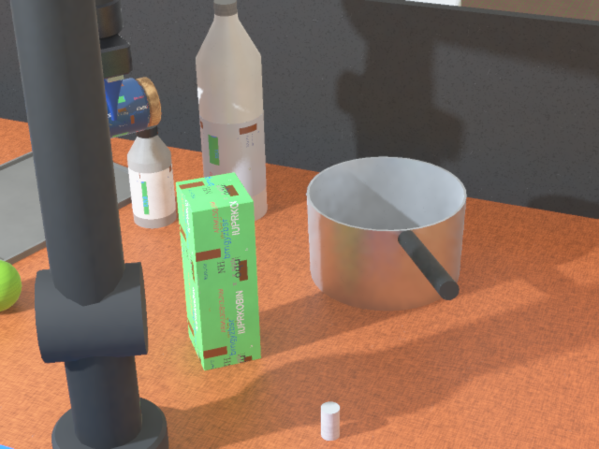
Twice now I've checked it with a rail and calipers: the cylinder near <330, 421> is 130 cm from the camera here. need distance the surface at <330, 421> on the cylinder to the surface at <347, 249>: Going straight from the surface at <330, 421> on the cylinder to the surface at <347, 249> covers 29.9 cm.
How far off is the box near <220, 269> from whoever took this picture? Measured from the camera, the box near <220, 269> is 137.4 cm away.
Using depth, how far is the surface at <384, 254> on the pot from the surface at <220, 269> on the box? The direct distance between the surface at <384, 254> on the pot and the surface at <220, 269> on the box works out to 25.3 cm.
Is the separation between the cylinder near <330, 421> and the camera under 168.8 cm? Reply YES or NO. YES
